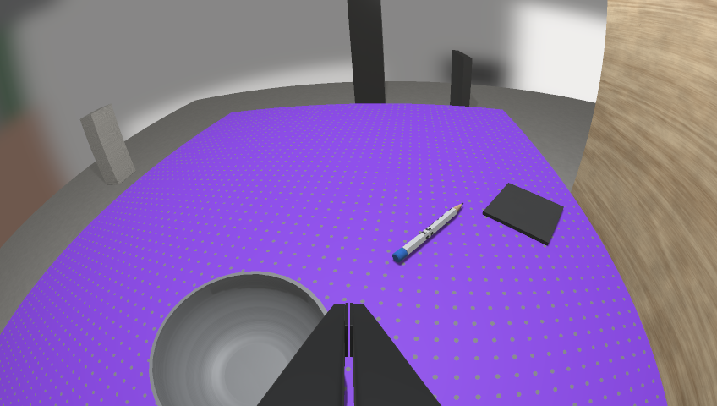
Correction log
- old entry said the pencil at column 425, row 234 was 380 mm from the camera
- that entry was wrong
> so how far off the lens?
271 mm
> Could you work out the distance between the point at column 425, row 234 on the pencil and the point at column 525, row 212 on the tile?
133 mm
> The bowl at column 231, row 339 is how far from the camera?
189 mm
